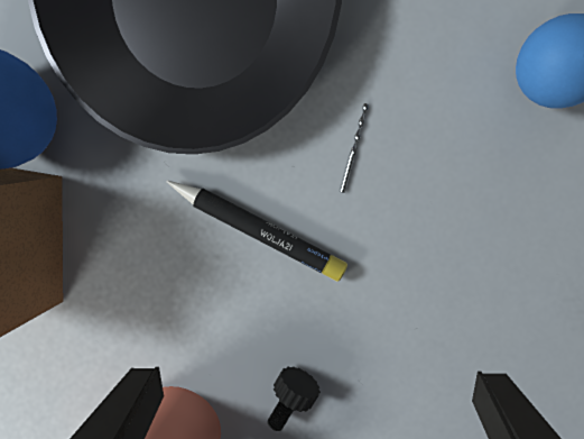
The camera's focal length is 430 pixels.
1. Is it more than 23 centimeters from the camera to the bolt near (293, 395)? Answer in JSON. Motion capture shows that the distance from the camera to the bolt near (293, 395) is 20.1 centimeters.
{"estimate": false}
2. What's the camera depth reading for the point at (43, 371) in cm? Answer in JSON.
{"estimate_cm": 24.9}
